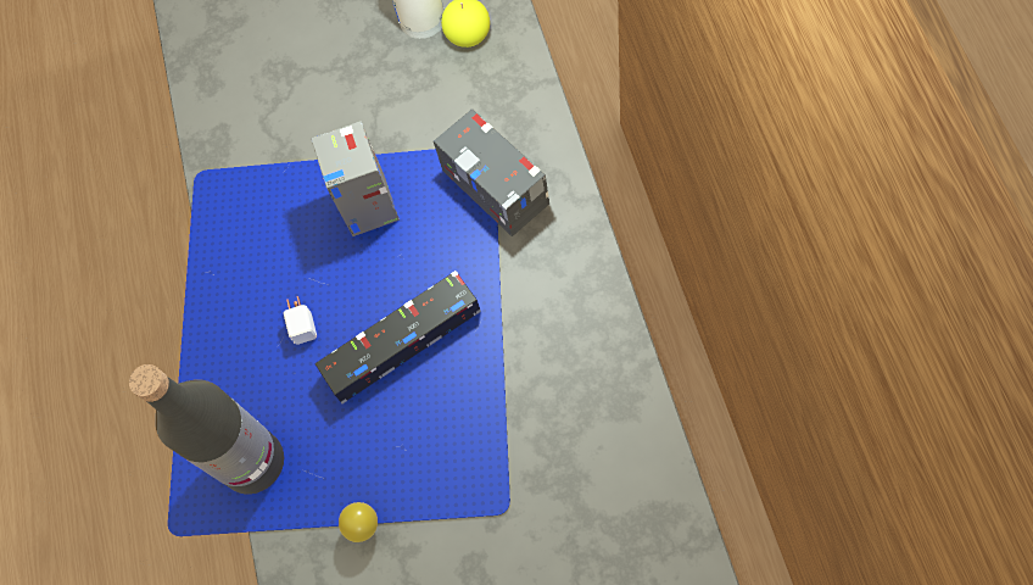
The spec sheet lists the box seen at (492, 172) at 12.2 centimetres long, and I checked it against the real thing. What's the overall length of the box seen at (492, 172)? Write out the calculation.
True span = 12.2 cm, as given
There's nothing to calculate: the length is 12.2 cm.
